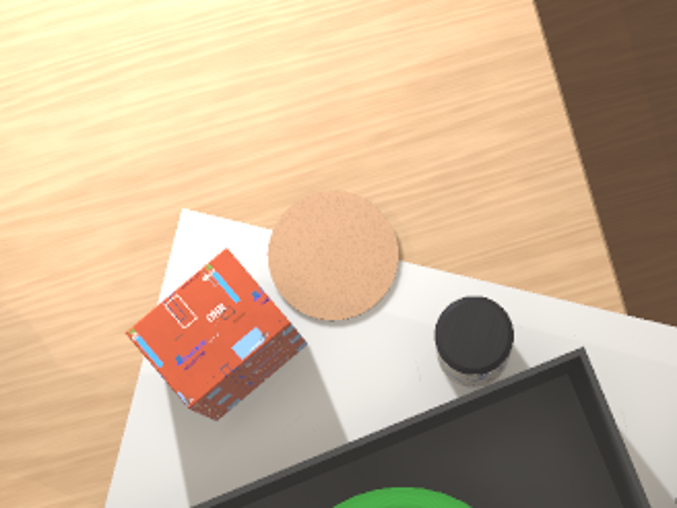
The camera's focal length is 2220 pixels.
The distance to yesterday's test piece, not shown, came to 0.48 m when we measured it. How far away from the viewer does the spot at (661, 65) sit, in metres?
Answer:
about 2.5 m
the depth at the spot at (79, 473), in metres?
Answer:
about 1.61 m
